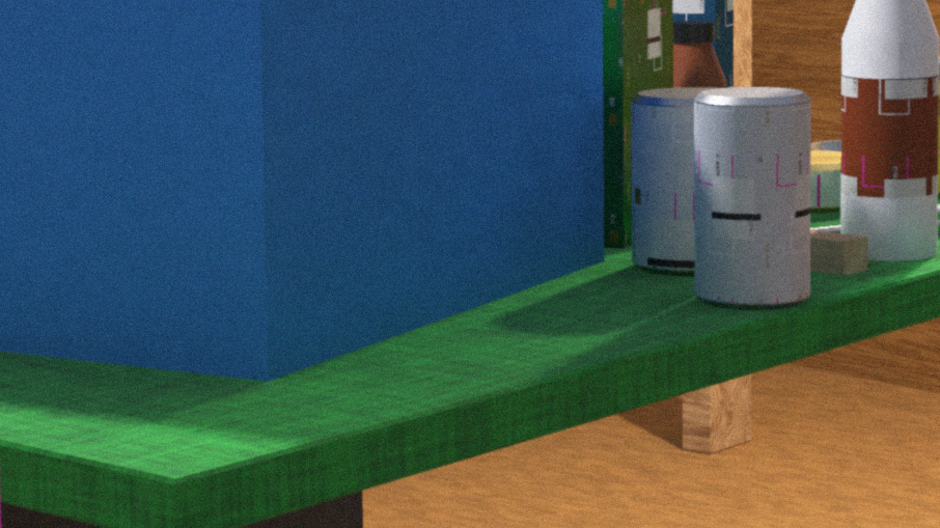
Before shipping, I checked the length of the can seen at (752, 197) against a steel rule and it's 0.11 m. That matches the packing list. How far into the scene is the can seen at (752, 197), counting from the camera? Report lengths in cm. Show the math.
Actual span ≈ 11.0 cm, as given
Endpoints: (752, 87), (752, 309)
Span in the image = 309 - 87 = 222 px
Focal length ≈ 2600 px
Distance = focal length * actual span / span in the image = 2600 * 11.0 / 222 = 128.8 cm
